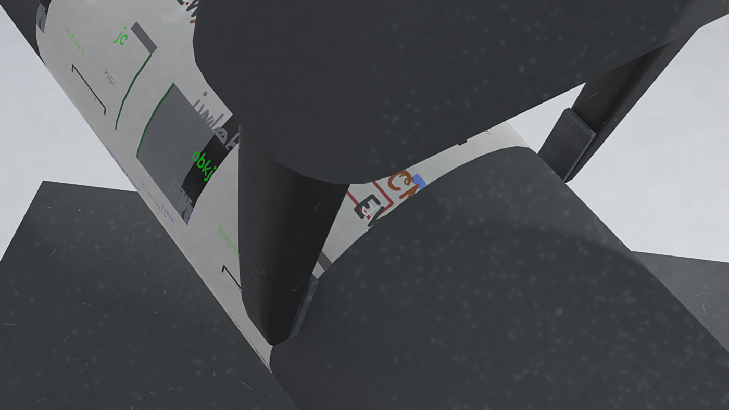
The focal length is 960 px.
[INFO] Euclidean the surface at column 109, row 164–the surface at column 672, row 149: 1020mm.
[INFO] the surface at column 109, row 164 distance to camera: 1731mm.
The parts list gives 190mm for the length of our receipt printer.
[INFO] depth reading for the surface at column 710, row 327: 547mm.
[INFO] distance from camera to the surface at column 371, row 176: 133mm.
